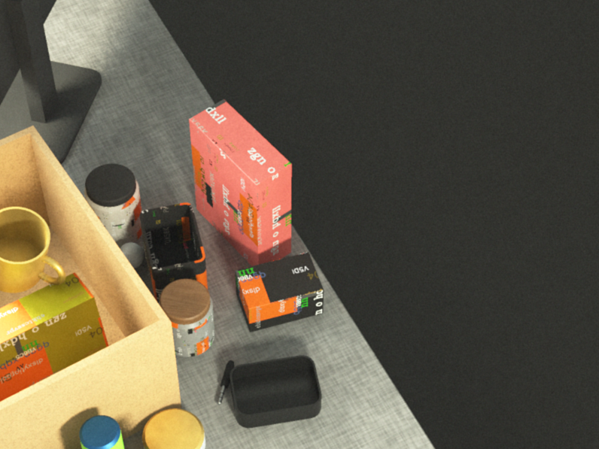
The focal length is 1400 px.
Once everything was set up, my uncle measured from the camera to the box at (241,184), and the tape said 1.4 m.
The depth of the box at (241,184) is 1.4 m.
